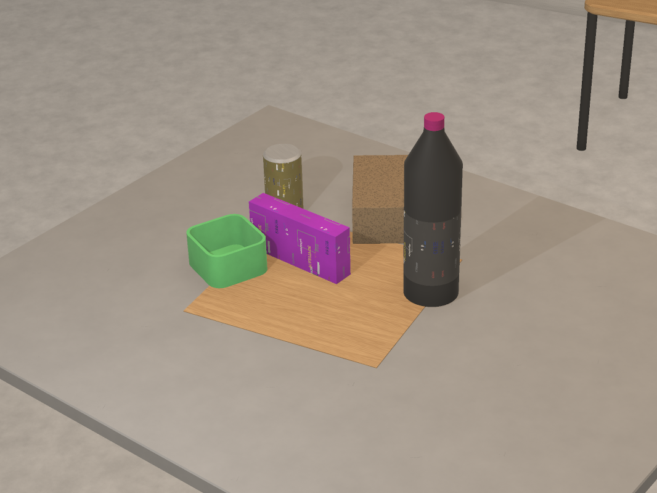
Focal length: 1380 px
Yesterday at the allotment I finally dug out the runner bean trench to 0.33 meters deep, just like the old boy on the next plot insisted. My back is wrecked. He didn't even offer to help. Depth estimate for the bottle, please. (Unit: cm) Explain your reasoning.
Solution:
Real span ≈ 8.7 cm
Edges: (404, 209), (461, 210)
Span in the image = √((461 - 404)² + (210 - 209)²) = 57 px
Distance from the camera = focal length × real span / span in the image = 1380 × 8.7 / 57 = 210.6 cm
